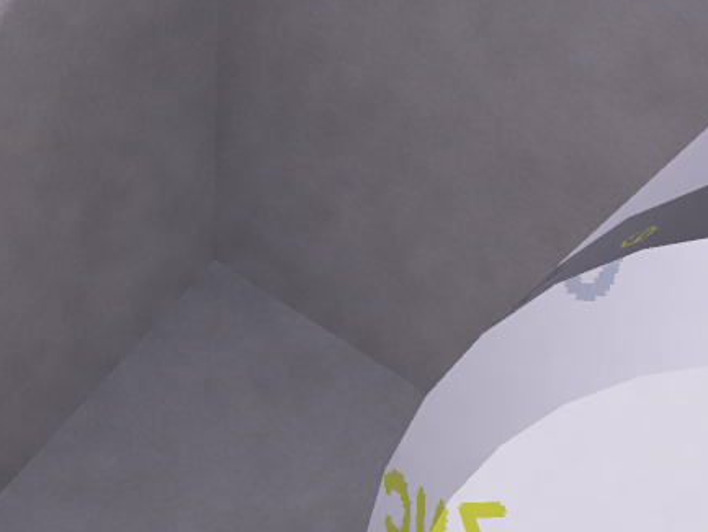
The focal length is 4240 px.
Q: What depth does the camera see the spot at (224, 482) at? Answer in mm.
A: 486 millimetres
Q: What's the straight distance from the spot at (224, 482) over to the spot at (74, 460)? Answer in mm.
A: 18 millimetres
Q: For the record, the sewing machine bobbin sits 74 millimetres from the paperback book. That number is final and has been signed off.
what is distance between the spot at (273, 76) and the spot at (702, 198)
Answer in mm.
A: 196 millimetres
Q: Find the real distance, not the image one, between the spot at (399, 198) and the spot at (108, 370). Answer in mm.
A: 47 millimetres
